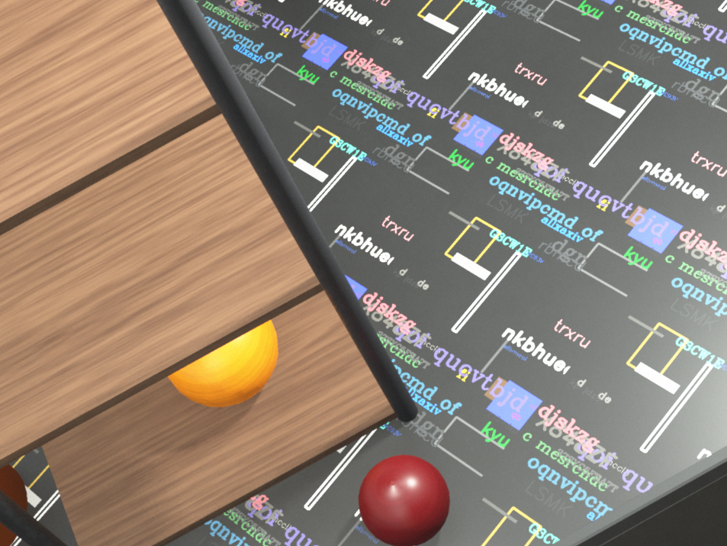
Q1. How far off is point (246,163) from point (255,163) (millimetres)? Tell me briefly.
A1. Around 166 millimeters.

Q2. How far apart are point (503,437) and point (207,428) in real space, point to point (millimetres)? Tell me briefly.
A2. My estimate is 202 millimeters.

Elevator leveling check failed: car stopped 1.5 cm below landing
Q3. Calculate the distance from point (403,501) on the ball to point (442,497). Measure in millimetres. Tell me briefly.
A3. Looks like 26 millimeters.

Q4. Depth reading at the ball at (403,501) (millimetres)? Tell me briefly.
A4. Estimated at 921 millimeters.

